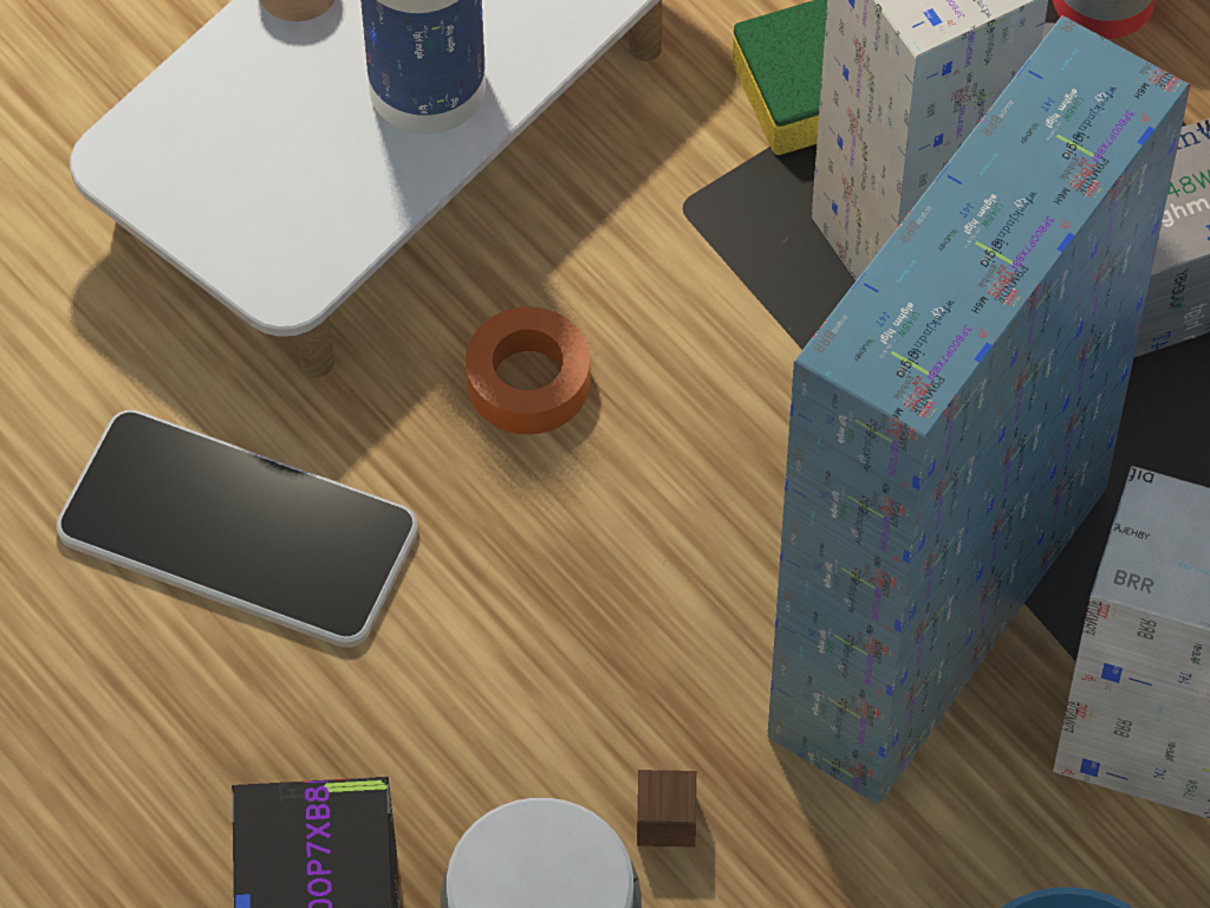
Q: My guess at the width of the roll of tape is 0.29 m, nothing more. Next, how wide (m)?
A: 0.05
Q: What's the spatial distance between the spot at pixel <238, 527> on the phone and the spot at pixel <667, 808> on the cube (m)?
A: 0.24
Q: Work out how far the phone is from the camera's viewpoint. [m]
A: 1.84
